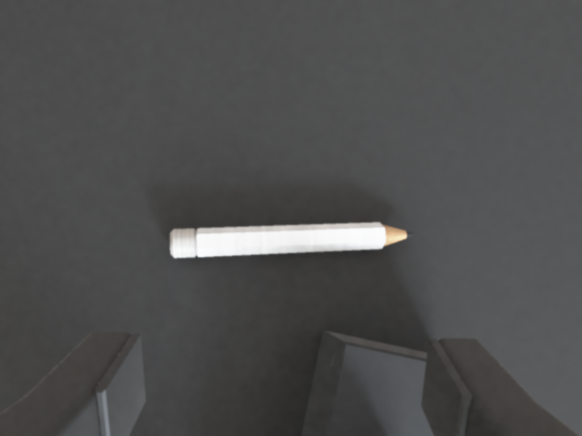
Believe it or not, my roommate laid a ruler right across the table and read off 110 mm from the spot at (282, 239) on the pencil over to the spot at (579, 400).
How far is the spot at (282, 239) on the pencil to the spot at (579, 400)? 110 mm
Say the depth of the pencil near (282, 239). 123 mm
